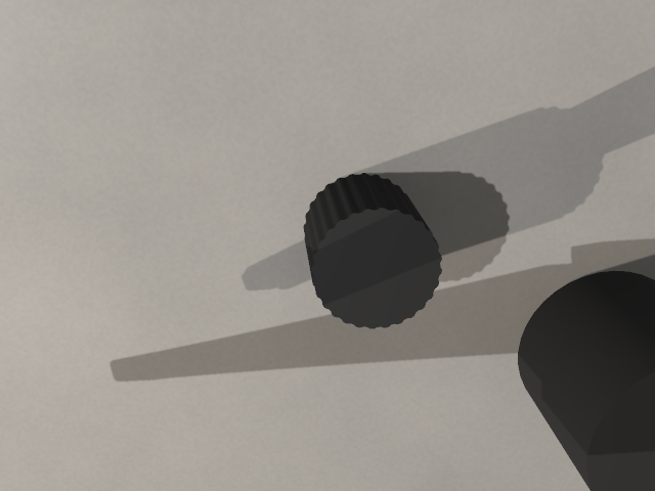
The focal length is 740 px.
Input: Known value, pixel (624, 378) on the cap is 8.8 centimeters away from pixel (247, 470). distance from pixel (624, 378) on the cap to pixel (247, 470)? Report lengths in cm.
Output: 8.8 centimeters
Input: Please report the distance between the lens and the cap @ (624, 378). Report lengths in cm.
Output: 13.2 centimeters
